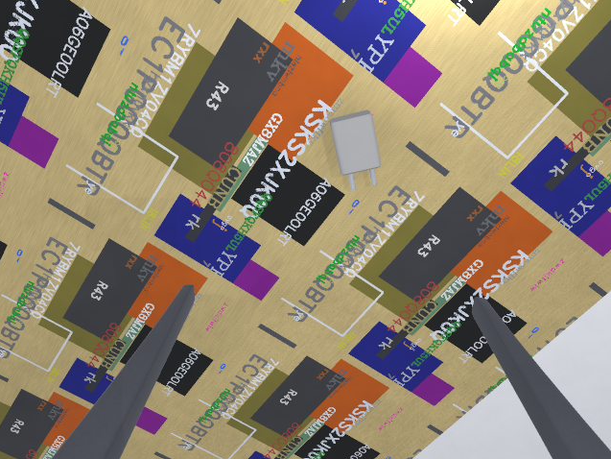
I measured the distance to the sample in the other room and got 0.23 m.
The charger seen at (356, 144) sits 0.36 m from the camera.
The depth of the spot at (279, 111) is 0.38 m.
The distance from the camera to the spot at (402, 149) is 0.39 m.
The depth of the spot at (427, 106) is 0.37 m.
